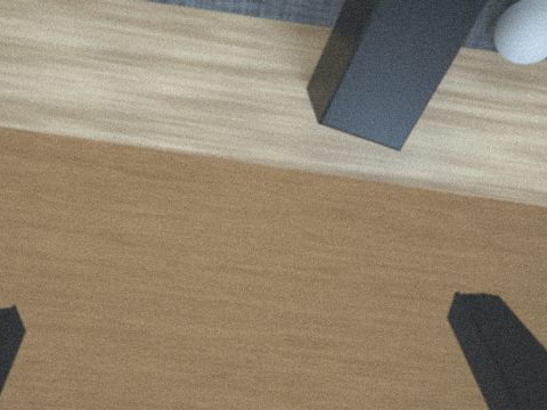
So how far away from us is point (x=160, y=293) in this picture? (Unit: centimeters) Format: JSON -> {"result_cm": 135}
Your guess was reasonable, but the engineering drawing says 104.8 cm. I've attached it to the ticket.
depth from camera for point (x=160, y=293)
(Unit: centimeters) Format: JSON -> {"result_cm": 104.8}
